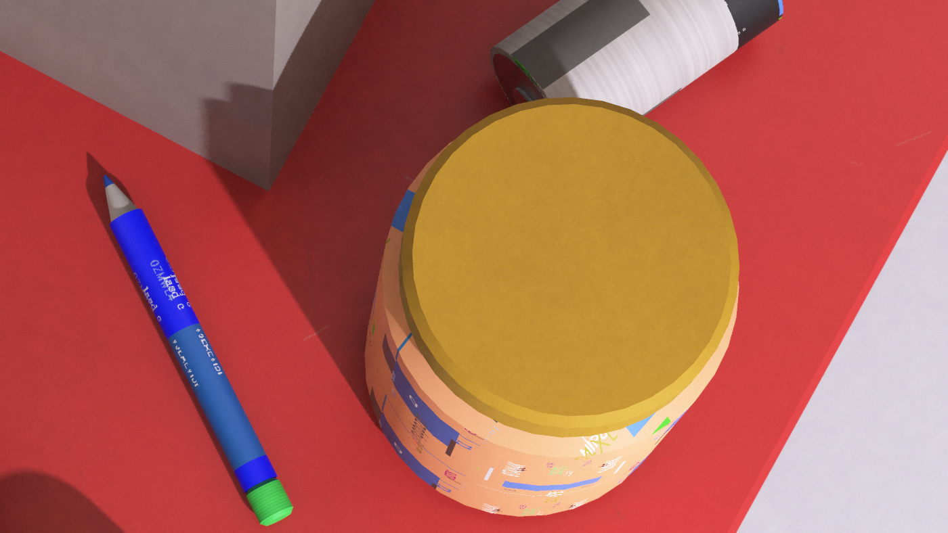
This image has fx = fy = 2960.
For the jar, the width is 7.1 centimeters.
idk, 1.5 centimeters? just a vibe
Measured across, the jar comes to 7.1 centimeters.
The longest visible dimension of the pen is 8.9 centimeters.
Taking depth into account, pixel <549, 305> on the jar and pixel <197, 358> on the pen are 12.4 centimeters apart.
